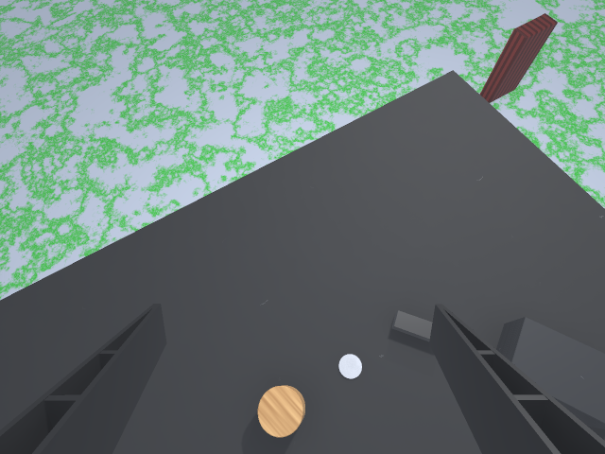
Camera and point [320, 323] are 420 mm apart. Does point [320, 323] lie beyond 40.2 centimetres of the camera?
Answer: yes
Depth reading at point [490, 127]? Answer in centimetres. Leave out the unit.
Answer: 52
